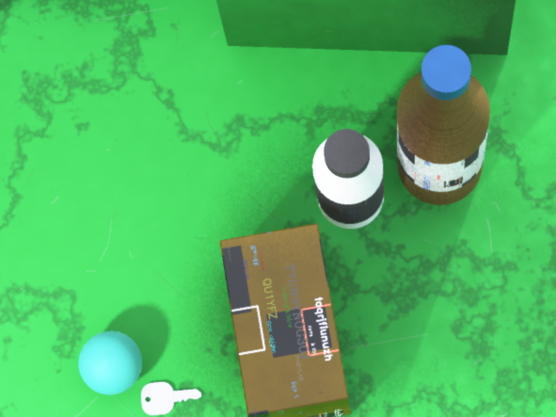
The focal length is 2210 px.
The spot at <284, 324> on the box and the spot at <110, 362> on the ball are 0.12 metres apart.
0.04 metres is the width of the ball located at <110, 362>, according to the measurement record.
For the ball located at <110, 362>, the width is 0.04 metres.
